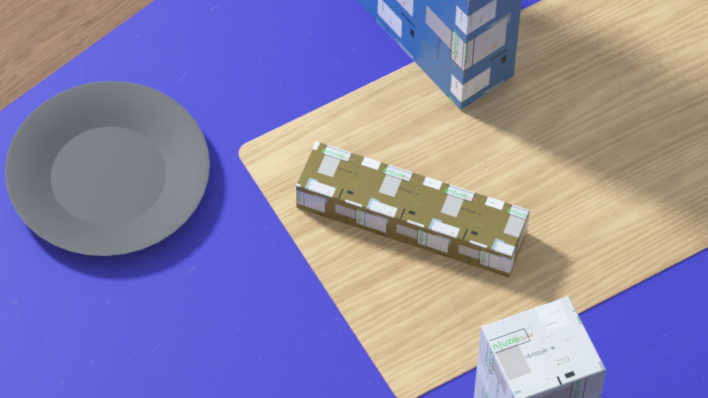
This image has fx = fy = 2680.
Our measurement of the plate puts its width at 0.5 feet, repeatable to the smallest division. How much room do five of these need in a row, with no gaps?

That comes to 2.5 feet.

